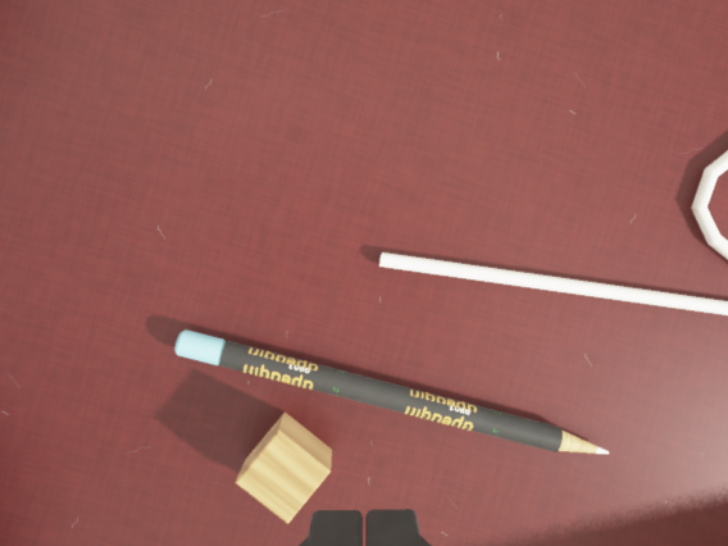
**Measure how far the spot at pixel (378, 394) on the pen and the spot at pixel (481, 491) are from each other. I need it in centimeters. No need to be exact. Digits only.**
5

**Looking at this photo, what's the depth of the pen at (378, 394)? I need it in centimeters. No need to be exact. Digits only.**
19

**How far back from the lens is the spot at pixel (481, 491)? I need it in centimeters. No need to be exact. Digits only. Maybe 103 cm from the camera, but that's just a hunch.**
21

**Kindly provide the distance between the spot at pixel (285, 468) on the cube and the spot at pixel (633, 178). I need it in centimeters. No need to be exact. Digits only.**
15

